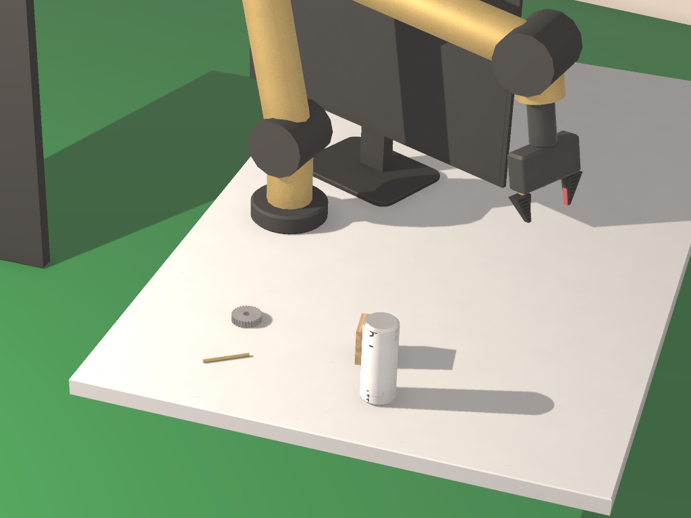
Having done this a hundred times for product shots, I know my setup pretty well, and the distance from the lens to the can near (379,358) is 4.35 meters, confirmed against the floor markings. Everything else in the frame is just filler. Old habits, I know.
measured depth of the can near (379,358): 4.35 meters.
